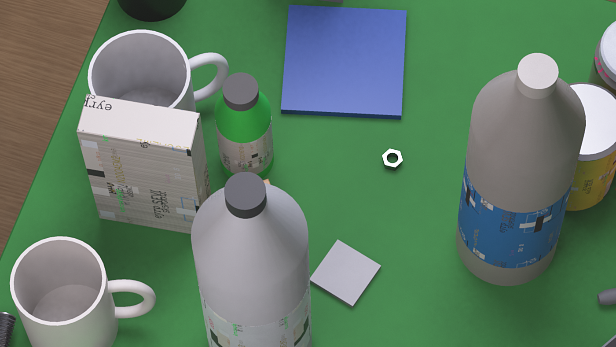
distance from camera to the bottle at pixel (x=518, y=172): 1.51 m
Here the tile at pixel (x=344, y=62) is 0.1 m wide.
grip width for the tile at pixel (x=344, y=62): 0.1 m
